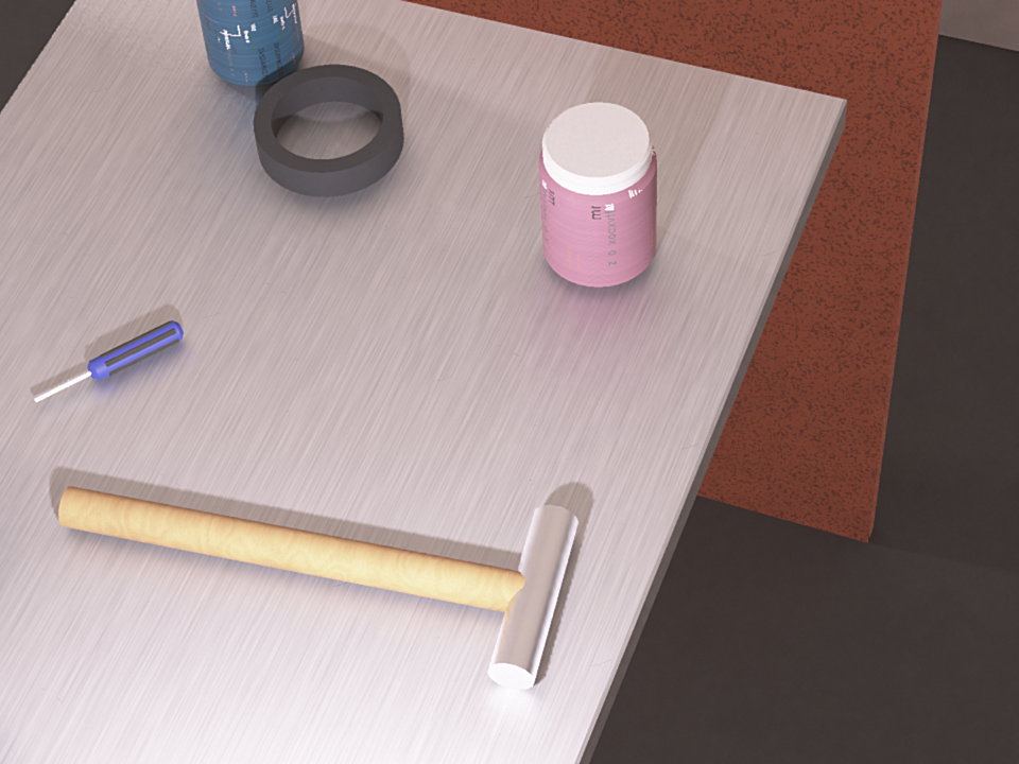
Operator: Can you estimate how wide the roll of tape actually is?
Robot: 0.1m.
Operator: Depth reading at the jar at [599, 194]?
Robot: 1.48m.
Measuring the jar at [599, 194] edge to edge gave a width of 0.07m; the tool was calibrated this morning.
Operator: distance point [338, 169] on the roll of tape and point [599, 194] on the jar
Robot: 0.2m.
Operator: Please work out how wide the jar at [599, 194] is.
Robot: 0.07m.
